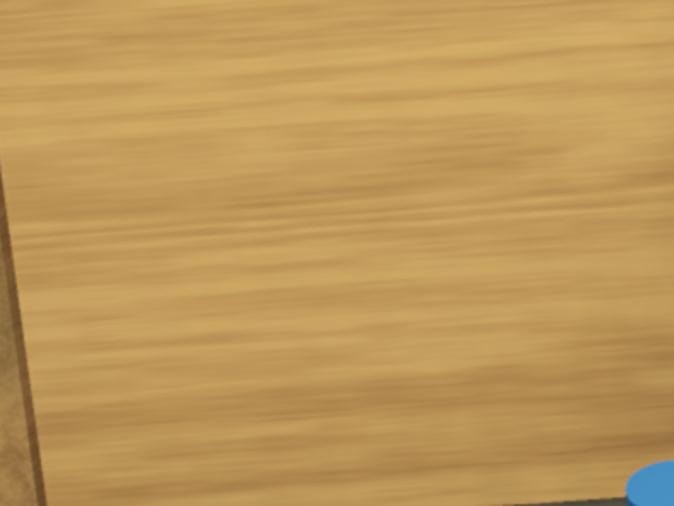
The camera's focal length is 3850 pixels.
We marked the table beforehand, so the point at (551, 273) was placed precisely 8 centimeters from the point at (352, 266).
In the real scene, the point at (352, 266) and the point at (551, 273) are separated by 8 centimeters, point to point.
